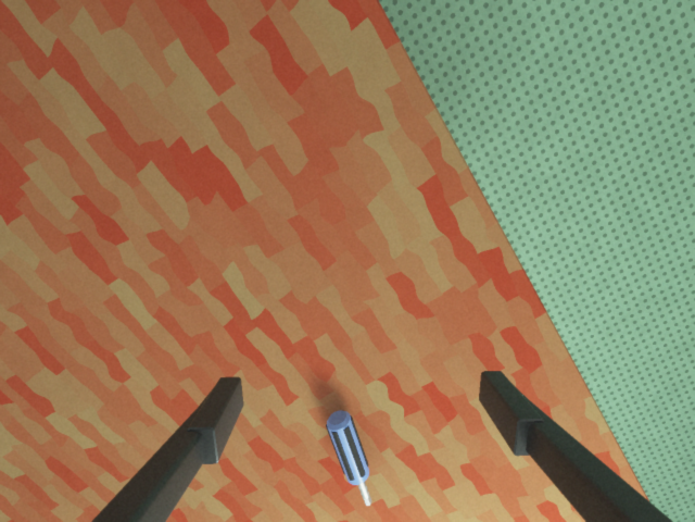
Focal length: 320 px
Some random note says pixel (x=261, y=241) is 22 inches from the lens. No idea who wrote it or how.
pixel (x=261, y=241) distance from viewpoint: 10.6 inches
